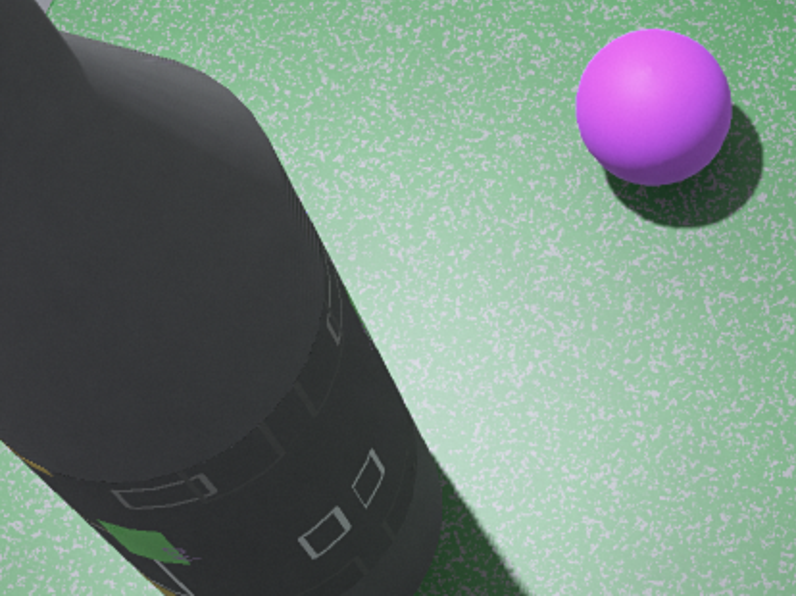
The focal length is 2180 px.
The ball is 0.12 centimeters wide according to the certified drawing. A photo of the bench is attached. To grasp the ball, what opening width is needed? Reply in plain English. 0.12 centimeters can't be right. It looks like about 4.2 centimeters.
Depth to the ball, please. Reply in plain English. I'd say 57.4 centimeters.
